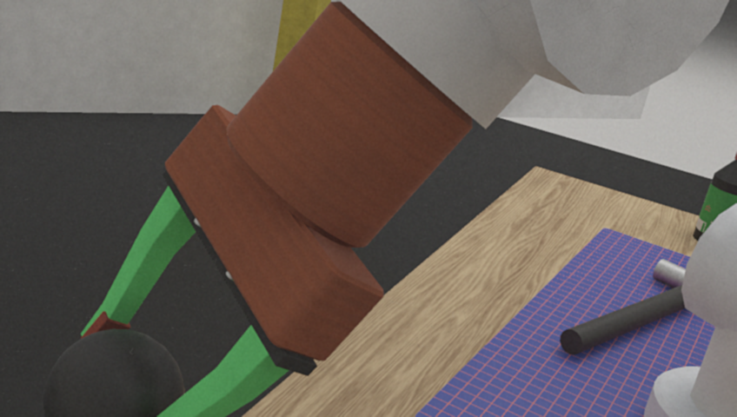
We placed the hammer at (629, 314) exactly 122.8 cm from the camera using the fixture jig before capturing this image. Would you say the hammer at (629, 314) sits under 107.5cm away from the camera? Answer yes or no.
no
